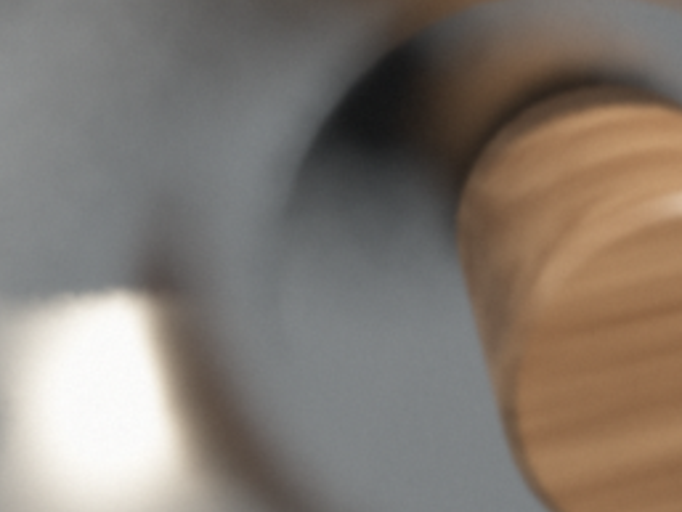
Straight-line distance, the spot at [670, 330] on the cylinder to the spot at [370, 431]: 7 centimetres.
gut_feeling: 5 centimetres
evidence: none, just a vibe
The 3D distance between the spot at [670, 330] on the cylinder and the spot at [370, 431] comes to 7 centimetres.
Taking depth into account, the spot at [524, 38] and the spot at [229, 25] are 4 centimetres apart.
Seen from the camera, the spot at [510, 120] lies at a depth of 16 centimetres.
